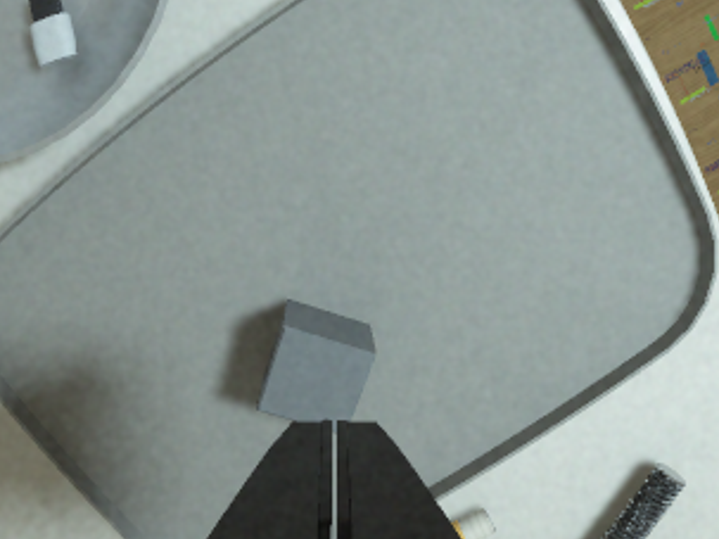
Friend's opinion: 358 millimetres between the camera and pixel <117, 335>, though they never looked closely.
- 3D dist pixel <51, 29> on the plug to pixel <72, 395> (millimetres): 159
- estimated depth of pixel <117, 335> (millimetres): 262
